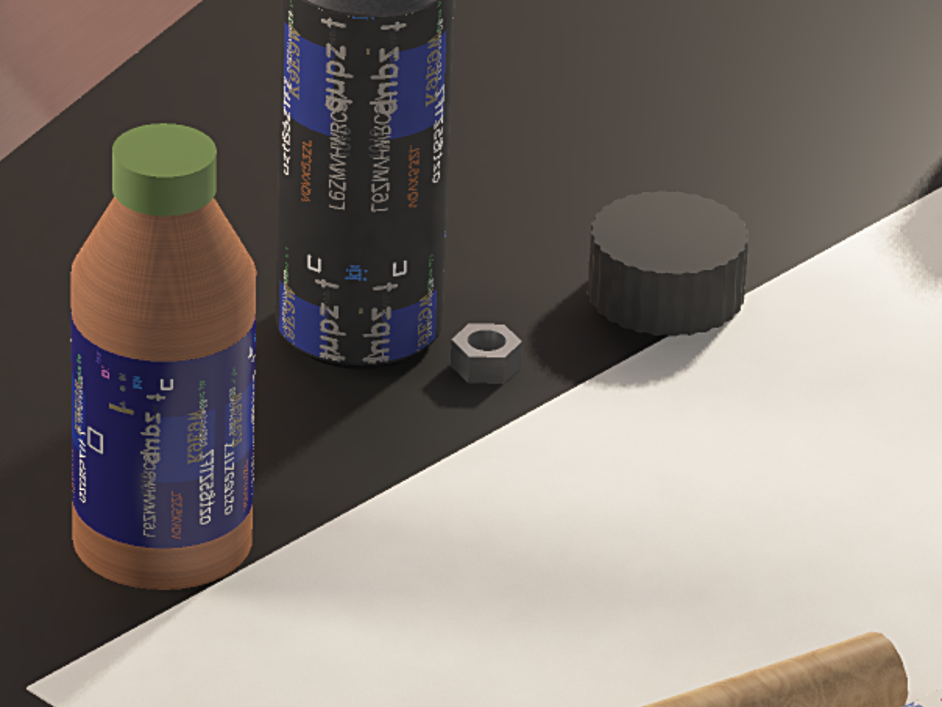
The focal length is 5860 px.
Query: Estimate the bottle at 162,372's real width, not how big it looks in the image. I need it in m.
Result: Around 0.05 metres
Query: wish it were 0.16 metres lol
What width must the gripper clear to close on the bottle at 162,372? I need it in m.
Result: Around 0.05 metres
